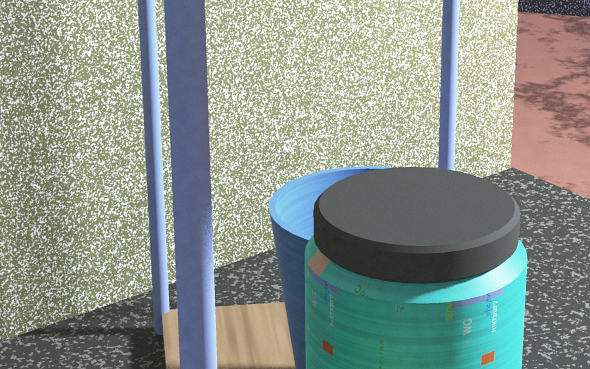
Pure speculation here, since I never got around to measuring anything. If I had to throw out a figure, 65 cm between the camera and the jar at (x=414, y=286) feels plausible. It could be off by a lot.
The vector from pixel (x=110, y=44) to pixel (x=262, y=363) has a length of 18.9 cm.
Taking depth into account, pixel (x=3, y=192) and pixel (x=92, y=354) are 9.6 cm apart.
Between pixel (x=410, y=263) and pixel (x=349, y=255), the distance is 2.3 cm.
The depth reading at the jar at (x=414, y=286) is 55.7 cm.
